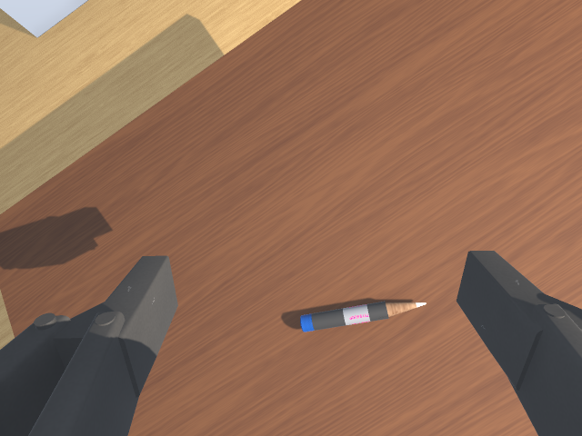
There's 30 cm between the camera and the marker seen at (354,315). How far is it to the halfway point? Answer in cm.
15 cm
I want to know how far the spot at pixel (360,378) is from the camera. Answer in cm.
30.1 cm
